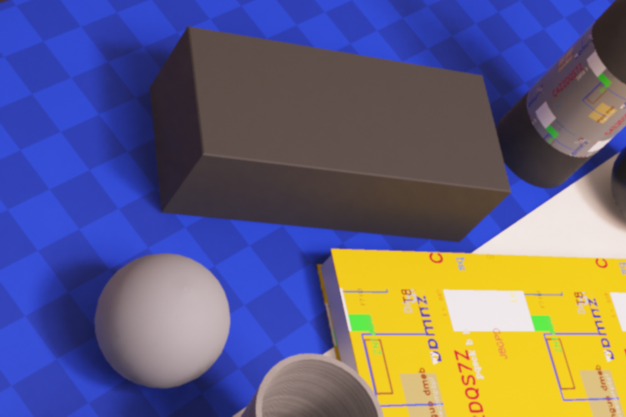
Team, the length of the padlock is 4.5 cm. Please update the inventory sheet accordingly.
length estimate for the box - 21 cm
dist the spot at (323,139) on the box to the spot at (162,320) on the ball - 16 cm
